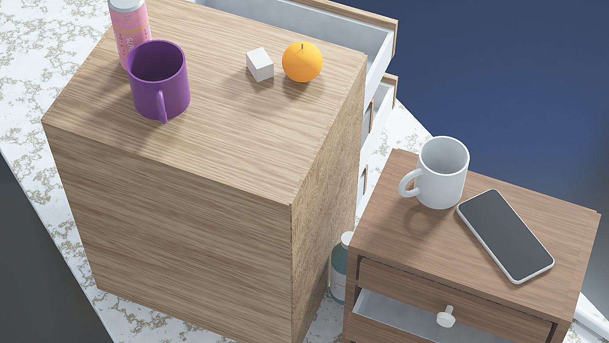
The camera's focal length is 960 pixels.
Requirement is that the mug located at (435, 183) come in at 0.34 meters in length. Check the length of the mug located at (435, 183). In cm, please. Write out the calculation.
Distance ≈ 144.7 cm
Opposite edges: (424, 204), (451, 137)
Apparent span = √((451 - 424)² + (204 - 137)²) = 72 px
True span = distance · apparent span / focal length = 144.7 · 72 / 960 = 10.9 cm
